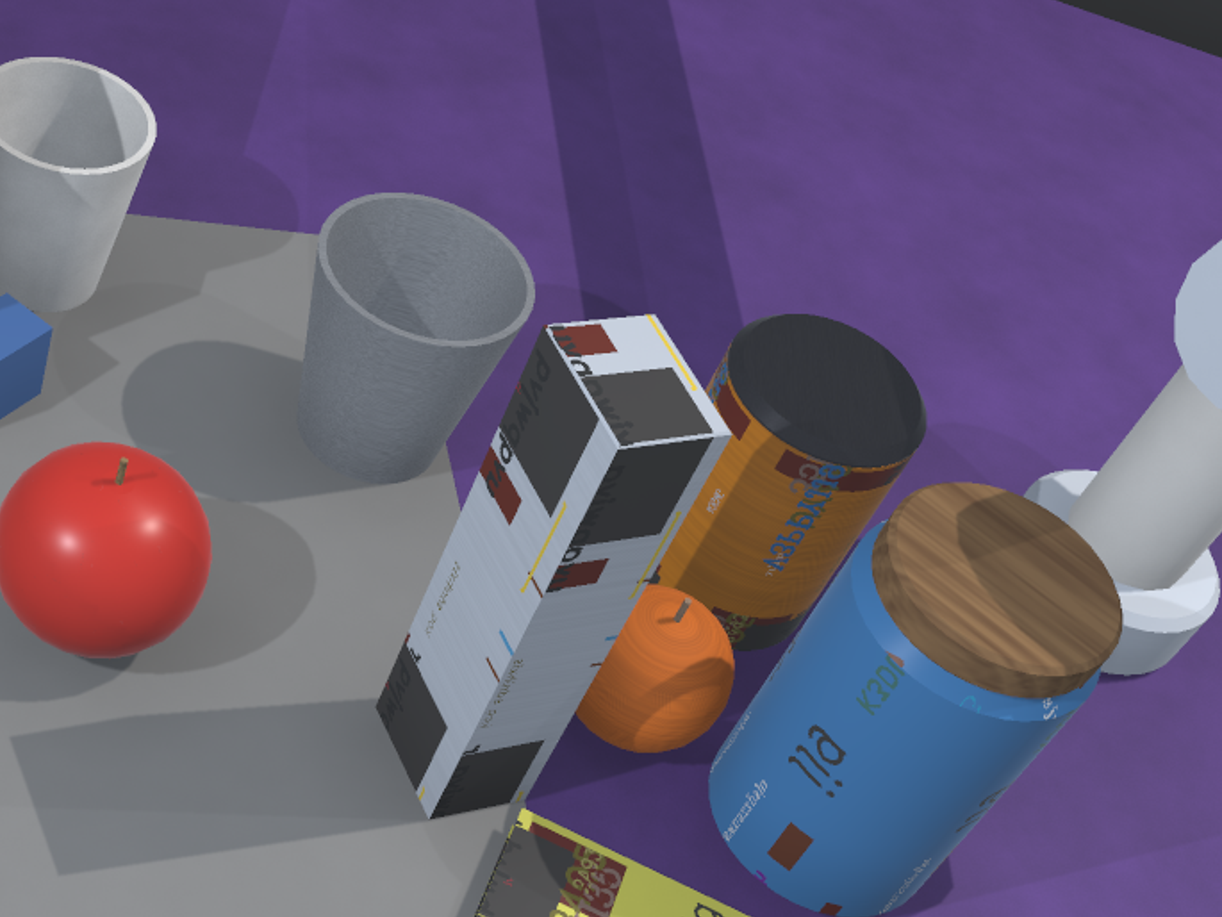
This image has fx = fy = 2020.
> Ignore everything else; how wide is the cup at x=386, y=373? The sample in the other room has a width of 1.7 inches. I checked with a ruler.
2.8 inches.
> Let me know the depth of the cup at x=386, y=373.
28.3 inches.
